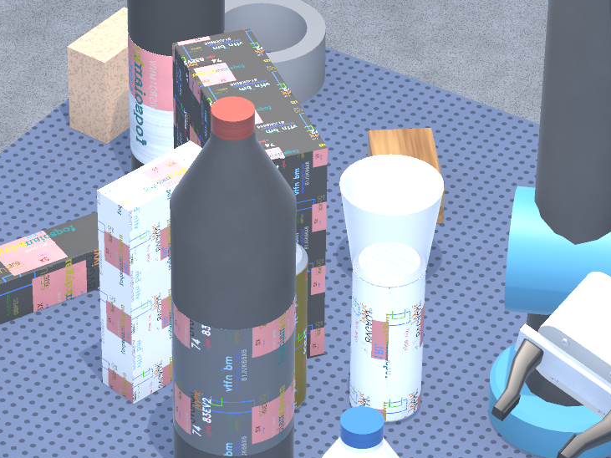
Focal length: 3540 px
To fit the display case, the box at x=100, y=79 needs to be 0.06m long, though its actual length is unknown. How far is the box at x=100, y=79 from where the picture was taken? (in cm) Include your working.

Real size ≈ 9.4 cm
Edge pixels: (97, 26), (99, 140)
Size in the image = √((99 − 97)² + (140 − 26)²) = 114 px
Depth = focal length × real size / size in the image = 3540 × 9.4 / 114 = 291.9 cm
